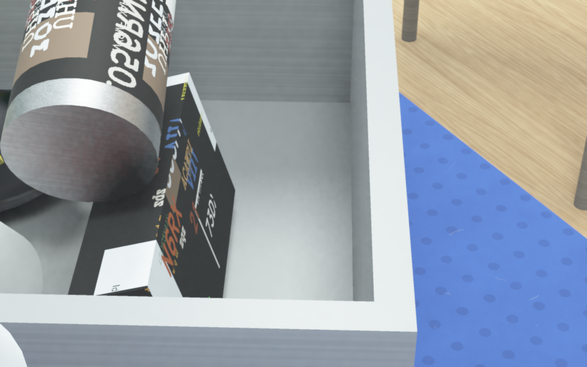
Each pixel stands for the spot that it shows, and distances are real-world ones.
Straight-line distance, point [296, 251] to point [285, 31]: 16.7 centimeters.
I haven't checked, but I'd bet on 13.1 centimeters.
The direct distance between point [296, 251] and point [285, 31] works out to 16.7 centimeters.
